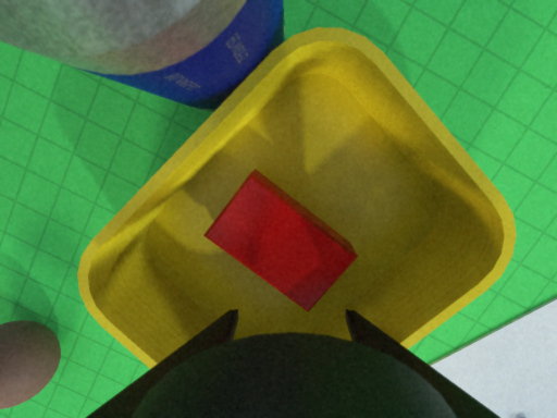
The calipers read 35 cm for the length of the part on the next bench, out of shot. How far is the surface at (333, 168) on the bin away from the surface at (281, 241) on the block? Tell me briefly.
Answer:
Around 4.4 cm.
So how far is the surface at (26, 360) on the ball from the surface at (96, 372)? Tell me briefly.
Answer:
Roughly 4.3 cm in a straight line.
